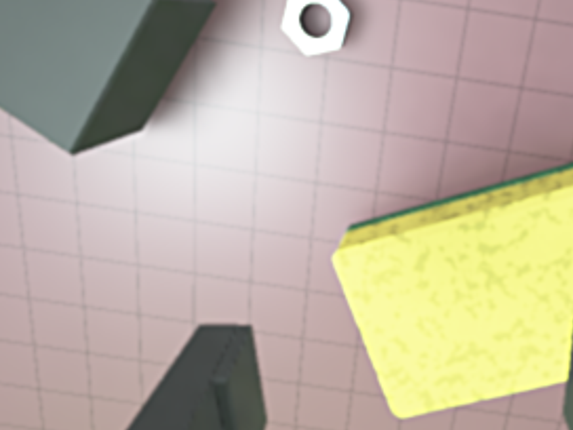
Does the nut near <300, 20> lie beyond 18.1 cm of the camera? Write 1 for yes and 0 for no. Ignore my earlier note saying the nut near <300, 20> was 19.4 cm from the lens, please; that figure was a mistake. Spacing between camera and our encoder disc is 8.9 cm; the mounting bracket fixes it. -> 0.
